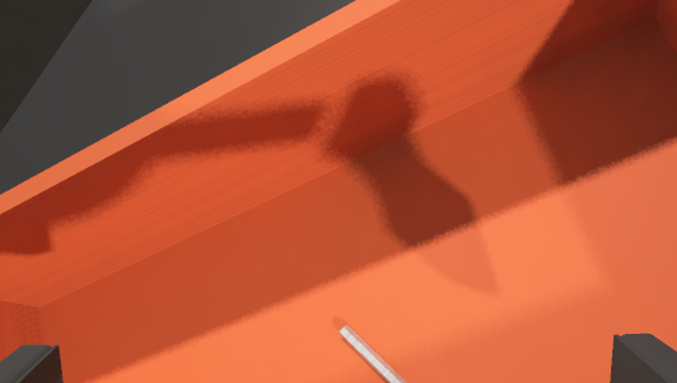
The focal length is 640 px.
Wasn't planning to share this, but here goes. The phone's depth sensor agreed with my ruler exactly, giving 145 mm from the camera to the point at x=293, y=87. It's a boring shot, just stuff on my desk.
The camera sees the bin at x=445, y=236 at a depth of 168 mm.
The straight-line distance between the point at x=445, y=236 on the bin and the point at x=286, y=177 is 48 mm.
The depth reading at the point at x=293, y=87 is 145 mm.
